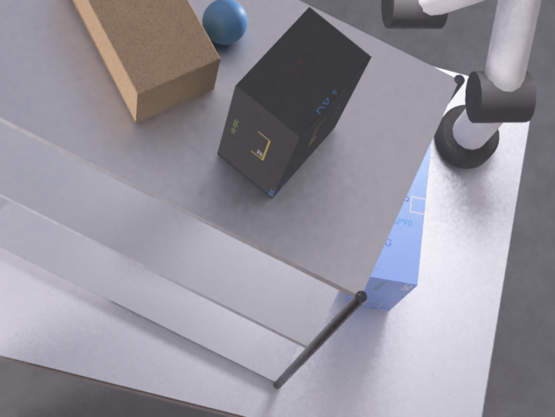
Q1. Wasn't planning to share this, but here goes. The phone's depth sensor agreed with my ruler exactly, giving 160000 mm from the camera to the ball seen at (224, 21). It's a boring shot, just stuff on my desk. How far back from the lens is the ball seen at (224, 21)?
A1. 160000 mm can't be right. It looks like about 1034 mm.

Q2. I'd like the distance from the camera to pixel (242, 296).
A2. 1268 mm from the camera.

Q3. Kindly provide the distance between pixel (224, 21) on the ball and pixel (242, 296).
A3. Roughly 358 mm.

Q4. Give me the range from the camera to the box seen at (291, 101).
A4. 890 mm from the camera.

